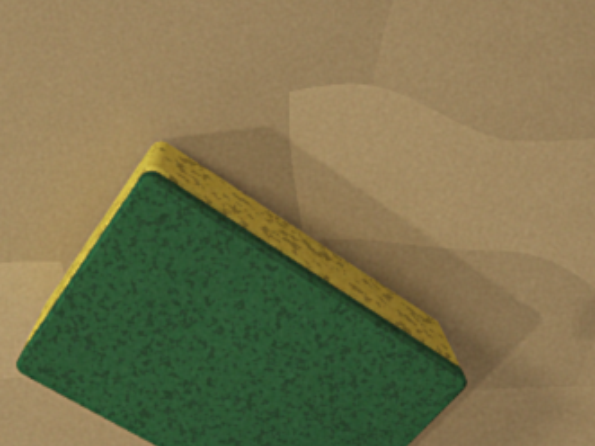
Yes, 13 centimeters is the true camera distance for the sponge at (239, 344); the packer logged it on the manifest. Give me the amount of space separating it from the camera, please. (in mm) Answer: 130
